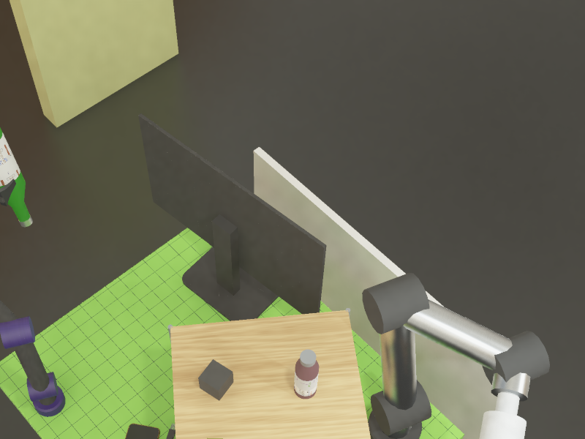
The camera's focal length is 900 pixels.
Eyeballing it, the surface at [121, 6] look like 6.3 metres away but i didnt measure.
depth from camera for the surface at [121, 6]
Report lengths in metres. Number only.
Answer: 3.46
